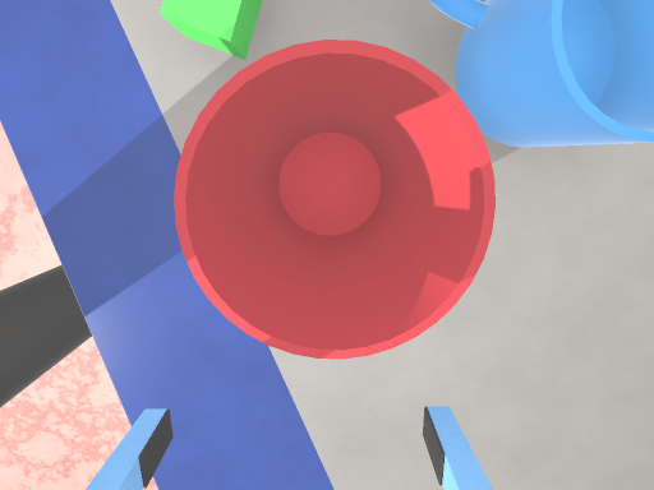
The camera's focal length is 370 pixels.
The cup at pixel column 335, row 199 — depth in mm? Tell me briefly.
Roughly 198 mm.

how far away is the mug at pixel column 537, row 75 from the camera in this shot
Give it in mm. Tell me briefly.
It's roughly 122 mm from the lens.

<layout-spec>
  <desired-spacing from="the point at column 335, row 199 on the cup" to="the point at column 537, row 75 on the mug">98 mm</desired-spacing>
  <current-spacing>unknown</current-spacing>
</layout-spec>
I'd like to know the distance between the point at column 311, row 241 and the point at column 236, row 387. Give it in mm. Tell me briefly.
About 110 mm apart.

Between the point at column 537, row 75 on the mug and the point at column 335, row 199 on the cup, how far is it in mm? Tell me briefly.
~105 mm

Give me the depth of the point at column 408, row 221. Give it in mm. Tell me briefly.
152 mm.

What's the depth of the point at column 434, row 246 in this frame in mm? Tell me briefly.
The point at column 434, row 246 sits about 124 mm away.

